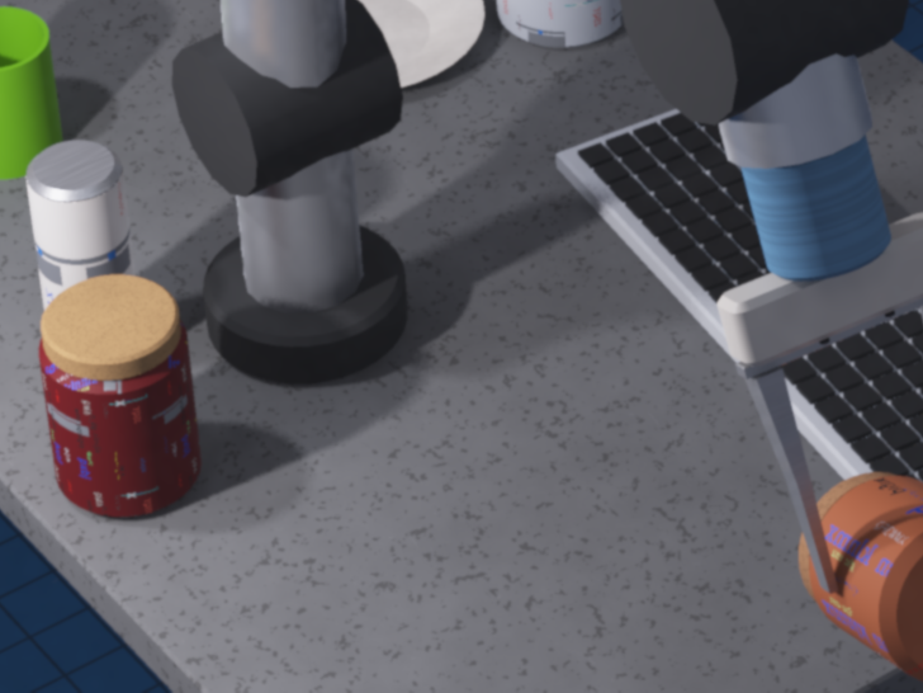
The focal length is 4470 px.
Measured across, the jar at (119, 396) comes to 8 cm.
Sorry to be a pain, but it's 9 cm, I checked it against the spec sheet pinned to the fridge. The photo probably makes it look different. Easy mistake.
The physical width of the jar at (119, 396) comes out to 9 cm.
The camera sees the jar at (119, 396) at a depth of 269 cm.
